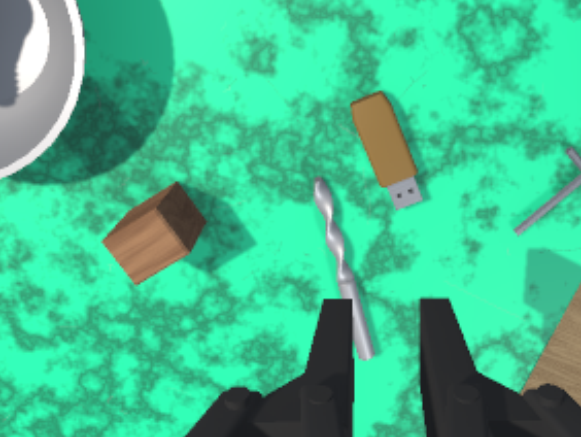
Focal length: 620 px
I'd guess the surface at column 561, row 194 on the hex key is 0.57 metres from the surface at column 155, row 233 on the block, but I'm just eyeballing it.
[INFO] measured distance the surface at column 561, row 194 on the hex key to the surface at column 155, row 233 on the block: 0.17 metres.
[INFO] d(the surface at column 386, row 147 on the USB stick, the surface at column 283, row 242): 0.06 metres.
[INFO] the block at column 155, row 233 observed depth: 0.24 metres.
